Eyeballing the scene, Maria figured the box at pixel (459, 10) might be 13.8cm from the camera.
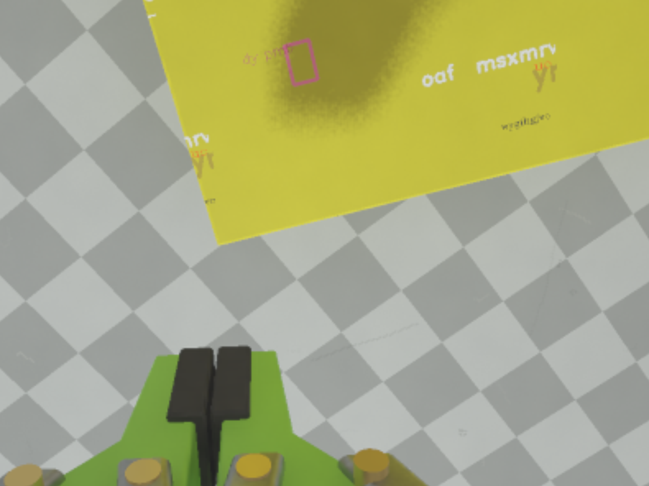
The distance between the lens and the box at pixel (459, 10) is 14.5cm.
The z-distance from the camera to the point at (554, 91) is 15.3cm.
